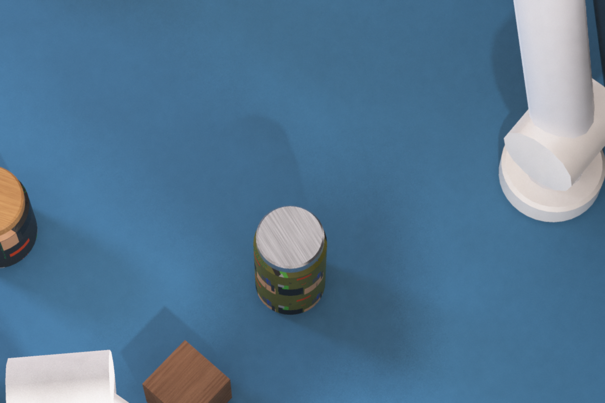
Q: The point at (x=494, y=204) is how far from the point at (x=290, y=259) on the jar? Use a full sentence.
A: The vector from the point at (x=290, y=259) on the jar to the point at (x=494, y=204) has a length of 0.28 metres.
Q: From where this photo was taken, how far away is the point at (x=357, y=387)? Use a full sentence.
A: The camera is separated from the point at (x=357, y=387) by 1.93 metres.
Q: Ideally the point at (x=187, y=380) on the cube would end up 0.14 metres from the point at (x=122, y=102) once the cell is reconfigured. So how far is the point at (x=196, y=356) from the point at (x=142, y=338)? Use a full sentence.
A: Taking depth into account, the point at (x=196, y=356) and the point at (x=142, y=338) are 0.09 metres apart.
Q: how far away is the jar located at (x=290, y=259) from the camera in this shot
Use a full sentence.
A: The camera sees the jar located at (x=290, y=259) at a depth of 1.84 metres.
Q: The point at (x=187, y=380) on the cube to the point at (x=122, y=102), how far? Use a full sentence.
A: Between the point at (x=187, y=380) on the cube and the point at (x=122, y=102), the distance is 0.34 metres.
